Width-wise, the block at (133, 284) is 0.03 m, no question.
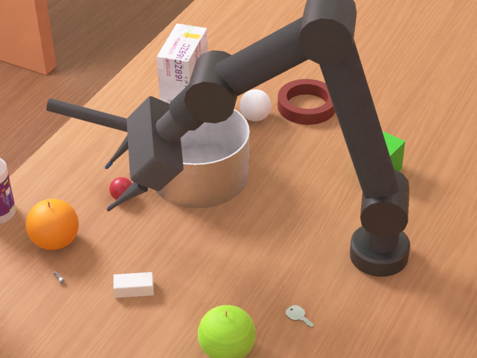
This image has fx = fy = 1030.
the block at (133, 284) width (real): 0.03 m
